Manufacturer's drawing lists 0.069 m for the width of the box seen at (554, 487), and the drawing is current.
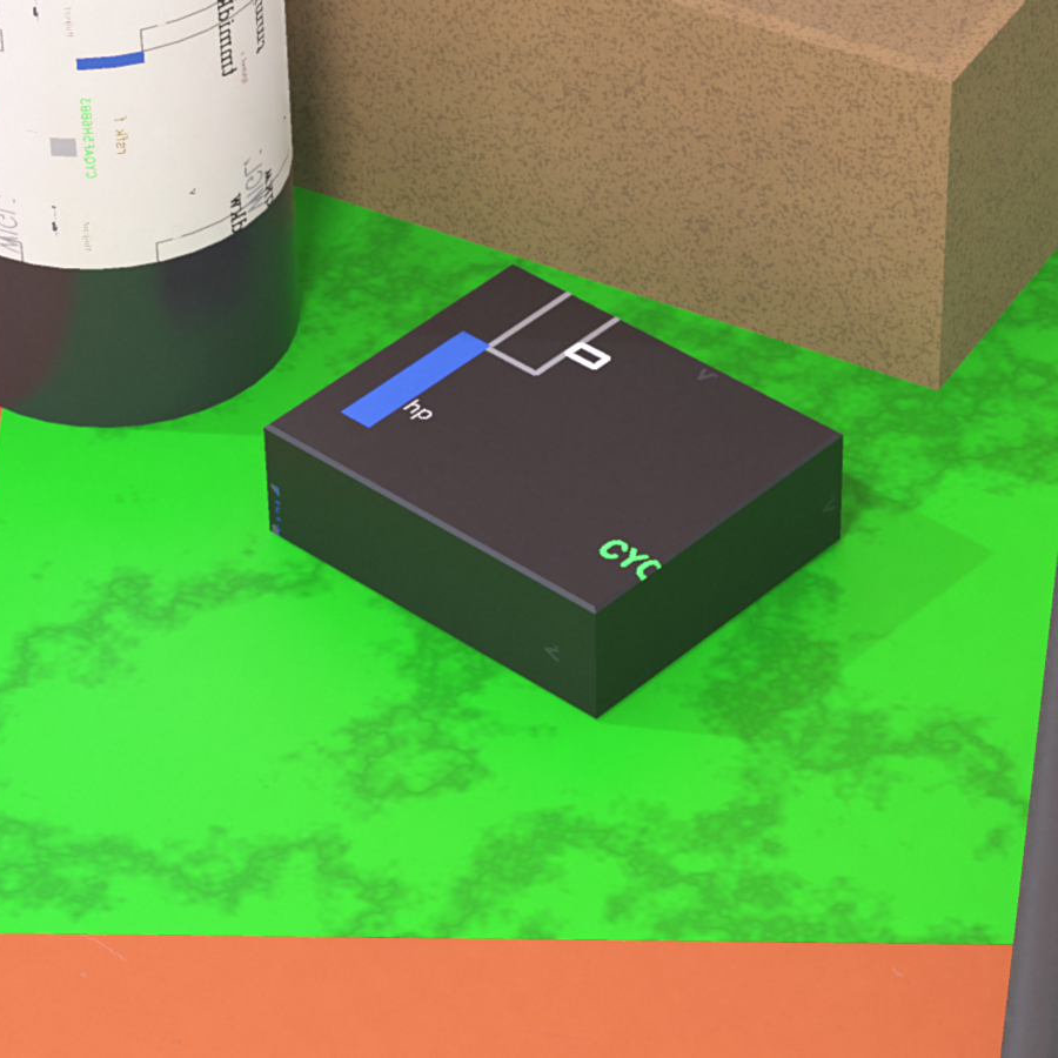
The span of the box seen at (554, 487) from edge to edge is 0.069 m.
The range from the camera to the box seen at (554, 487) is 0.731 m.
